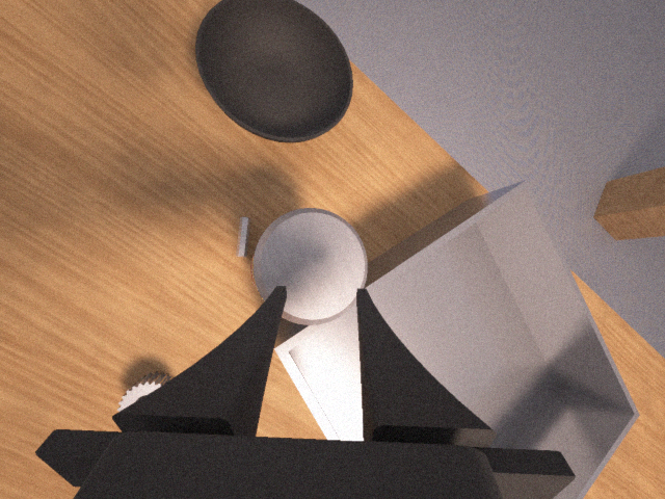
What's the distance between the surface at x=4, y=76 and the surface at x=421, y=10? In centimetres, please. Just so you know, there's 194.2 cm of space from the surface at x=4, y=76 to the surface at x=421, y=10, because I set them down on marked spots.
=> I get 194.2 cm.
